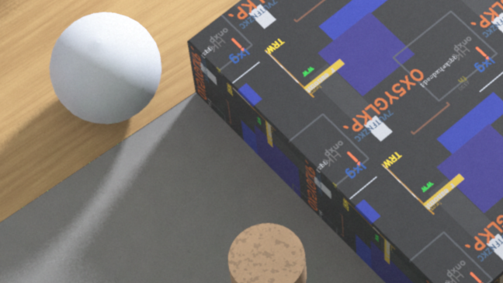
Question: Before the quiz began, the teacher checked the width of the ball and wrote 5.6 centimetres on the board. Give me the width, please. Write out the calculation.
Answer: Actual size = 5.6 cm (as stated)
There's nothing to calculate: the width is 5.6 cm.
